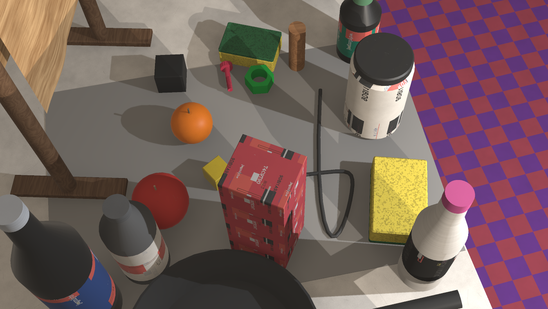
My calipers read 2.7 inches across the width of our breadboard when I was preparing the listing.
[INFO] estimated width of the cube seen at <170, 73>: 1.8 inches.
